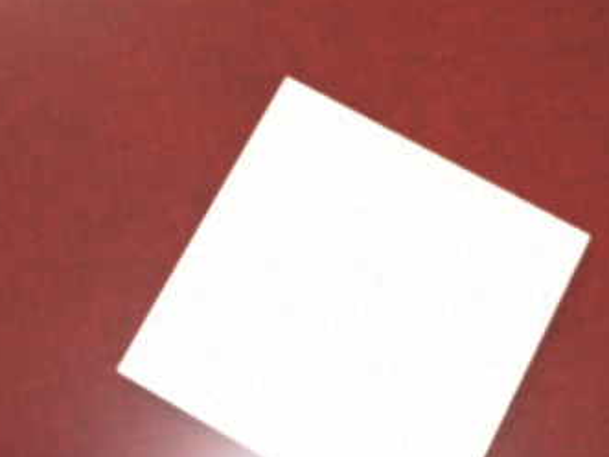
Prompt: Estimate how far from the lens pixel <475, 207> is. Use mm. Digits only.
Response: 260

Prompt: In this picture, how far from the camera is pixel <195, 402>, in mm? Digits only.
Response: 246

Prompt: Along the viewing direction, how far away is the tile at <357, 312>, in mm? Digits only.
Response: 253

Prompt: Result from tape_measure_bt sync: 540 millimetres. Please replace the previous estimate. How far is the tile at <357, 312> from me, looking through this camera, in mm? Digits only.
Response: 540

